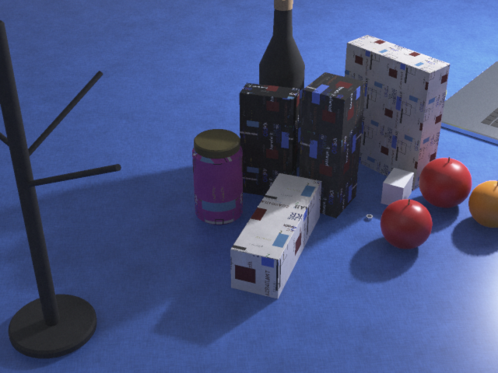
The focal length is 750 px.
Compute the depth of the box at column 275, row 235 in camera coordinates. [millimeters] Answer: Approximately 1046 mm.
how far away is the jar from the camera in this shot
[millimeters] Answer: Maybe 1130 mm.
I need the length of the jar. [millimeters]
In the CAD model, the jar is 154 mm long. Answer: According to the information above, 154 mm.
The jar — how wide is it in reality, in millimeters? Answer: 76 mm wide.
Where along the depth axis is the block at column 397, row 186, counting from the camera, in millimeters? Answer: Depth: 1248 mm.
